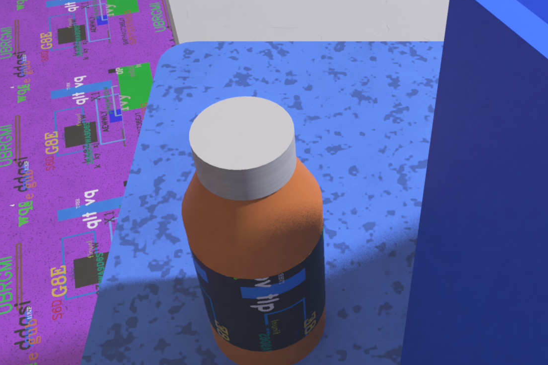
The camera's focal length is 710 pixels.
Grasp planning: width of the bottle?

~4.3 centimetres

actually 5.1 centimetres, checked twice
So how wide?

5.1 centimetres

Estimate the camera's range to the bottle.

~25 centimetres

